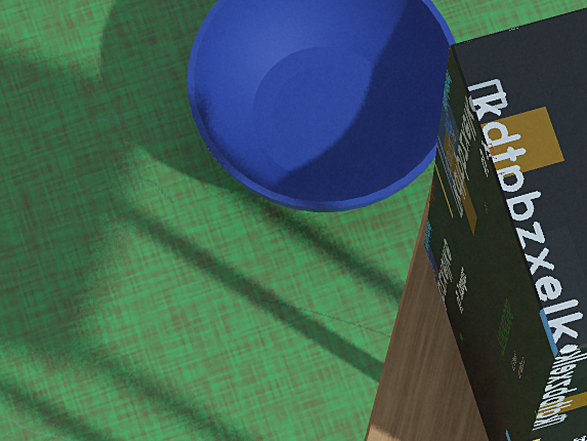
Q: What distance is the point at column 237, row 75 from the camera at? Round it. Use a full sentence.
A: Seen from the camera, the point at column 237, row 75 lies at a depth of 46 in.
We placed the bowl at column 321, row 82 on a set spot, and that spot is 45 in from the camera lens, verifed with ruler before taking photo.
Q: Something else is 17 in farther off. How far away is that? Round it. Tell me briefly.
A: That would be 62 in.
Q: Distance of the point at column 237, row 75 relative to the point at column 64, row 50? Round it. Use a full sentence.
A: Between the point at column 64, row 50 and the point at column 237, row 75, the distance is 3 in.
